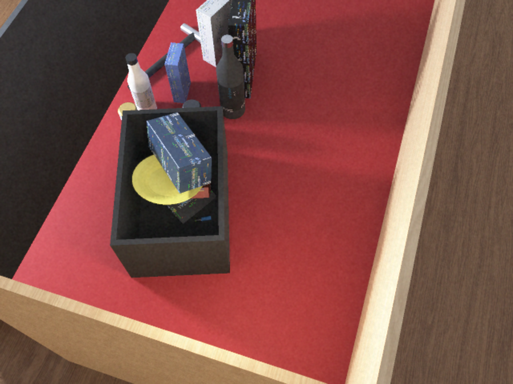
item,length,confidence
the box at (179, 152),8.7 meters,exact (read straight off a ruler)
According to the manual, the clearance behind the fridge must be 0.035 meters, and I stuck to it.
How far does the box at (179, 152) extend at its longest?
8.7 meters can't be right. It looks like about 0.21 meters.
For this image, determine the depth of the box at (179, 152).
Approximately 1.27 meters.
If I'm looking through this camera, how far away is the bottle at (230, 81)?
Around 1.49 meters.
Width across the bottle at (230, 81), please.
roughly 0.07 meters
